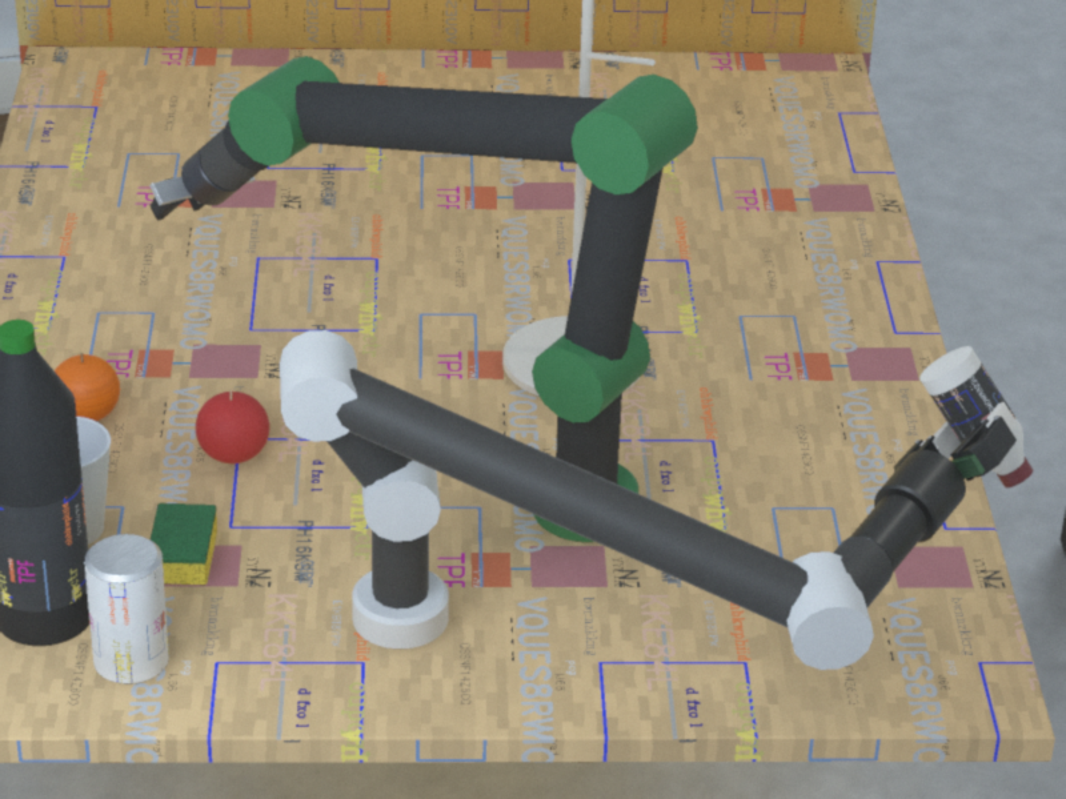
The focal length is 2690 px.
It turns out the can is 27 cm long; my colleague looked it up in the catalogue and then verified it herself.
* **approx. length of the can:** 27 cm.
